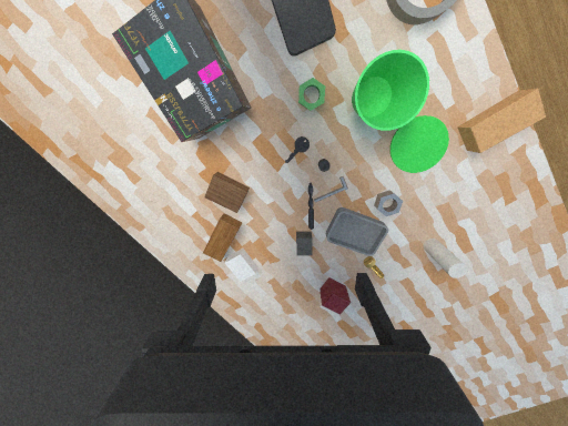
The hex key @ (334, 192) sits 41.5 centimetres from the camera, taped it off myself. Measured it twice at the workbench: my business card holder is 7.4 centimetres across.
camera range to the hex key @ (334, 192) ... 41.5 centimetres.
